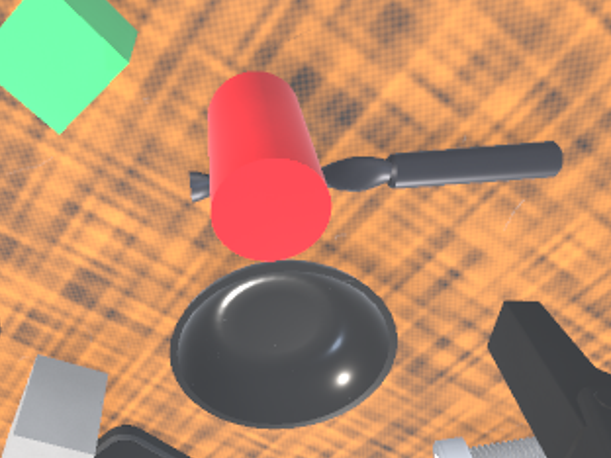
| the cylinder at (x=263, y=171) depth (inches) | 5.7 |
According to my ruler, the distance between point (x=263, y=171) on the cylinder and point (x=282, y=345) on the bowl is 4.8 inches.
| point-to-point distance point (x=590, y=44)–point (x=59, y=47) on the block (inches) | 6.1 |
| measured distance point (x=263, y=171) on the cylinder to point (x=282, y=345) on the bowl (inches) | 4.8 |
